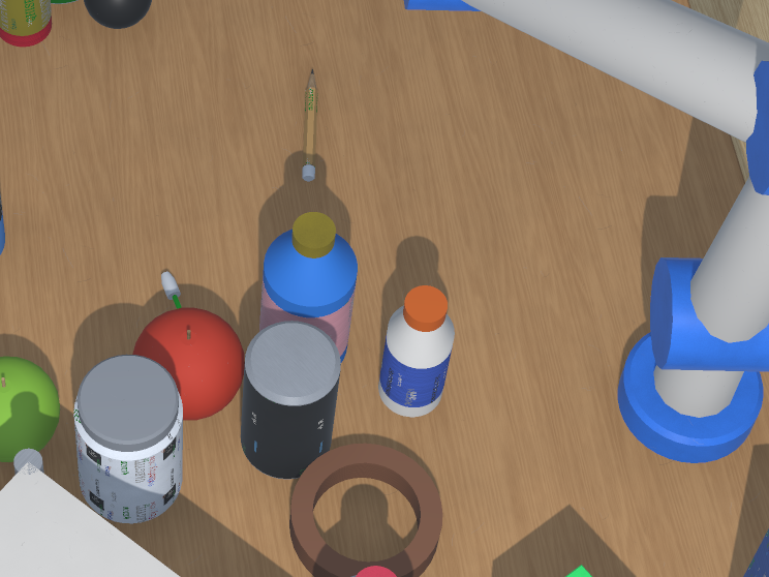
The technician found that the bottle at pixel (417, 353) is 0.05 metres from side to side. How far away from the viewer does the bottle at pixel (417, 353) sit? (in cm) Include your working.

True span ≈ 5.0 cm (as stated)
Edges: (385, 344), (449, 357)
Span in the image = √((449 − 385)² + (357 − 344)²) = 65 px
Focal length ≈ 2240 px
Distance from the camera = focal length × true span / span in the image = 2240 × 5.0 / 65 = 172.3 cm
